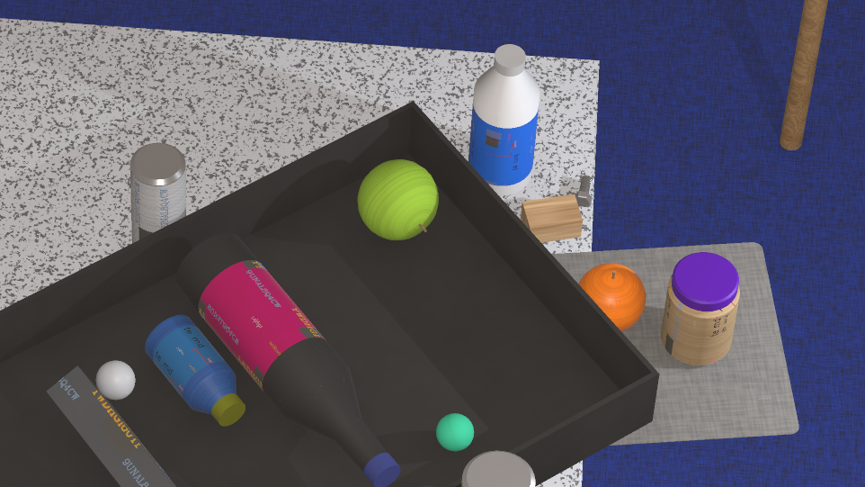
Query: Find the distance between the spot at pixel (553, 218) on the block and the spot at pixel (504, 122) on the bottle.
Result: 0.11 m
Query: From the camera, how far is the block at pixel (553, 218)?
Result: 3.83 m
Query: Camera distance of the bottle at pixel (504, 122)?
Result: 3.79 m
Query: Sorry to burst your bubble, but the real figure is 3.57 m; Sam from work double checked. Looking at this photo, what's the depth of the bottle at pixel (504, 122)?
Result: 3.57 m
